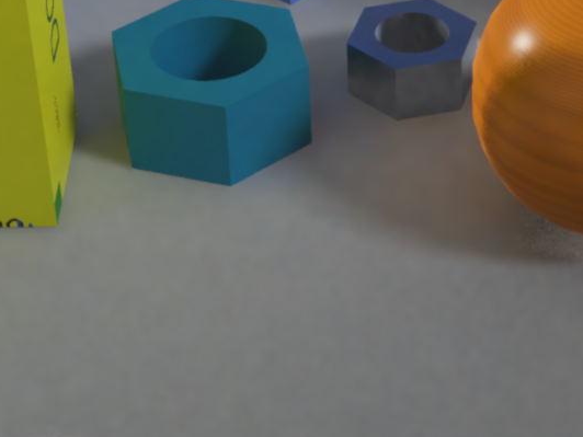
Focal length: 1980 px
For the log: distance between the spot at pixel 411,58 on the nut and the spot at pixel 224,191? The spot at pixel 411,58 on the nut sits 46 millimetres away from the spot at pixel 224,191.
46 millimetres
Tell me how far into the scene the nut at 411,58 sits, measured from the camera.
388 millimetres
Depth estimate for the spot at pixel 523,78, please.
335 millimetres
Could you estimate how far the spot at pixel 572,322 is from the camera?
344 millimetres
